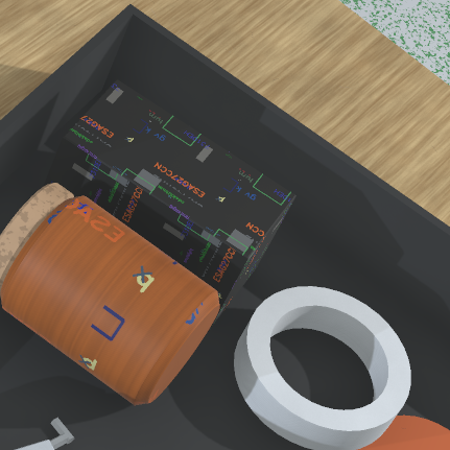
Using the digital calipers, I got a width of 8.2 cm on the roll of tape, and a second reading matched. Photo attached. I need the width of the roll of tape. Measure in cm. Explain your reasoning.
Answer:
Actual span = 8.2 cm, as given
Answer: 8.2 cm
